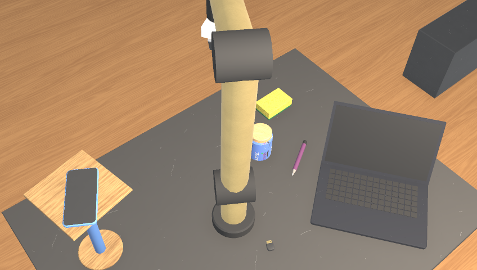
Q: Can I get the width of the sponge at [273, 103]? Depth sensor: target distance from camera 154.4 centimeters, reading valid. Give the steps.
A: Depth = 154.4 cm (from the question)
Endpoints: (267, 94), (279, 112)
Span in pixels = sqrt((279 - 267)^2 + (112 - 94)^2) = 22 px
Focal length ≈ 530 px
Real span = depth * span in pixels / focal length = 154.4 * 22 / 530 = 6.4 cm
